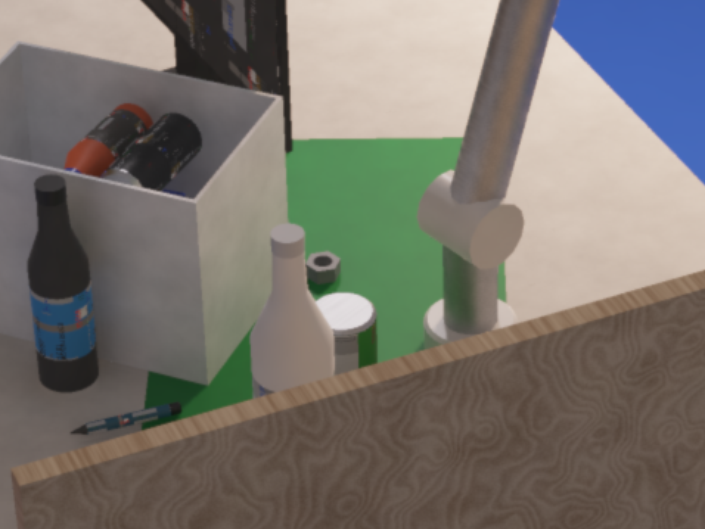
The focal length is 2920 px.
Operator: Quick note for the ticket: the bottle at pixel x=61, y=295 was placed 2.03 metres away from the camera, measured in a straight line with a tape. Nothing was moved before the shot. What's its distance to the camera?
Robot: 2.03 metres
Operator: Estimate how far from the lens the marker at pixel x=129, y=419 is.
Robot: 2.04 metres
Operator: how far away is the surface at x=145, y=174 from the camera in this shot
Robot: 2.05 metres
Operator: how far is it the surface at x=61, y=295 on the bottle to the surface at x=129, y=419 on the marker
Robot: 0.1 metres
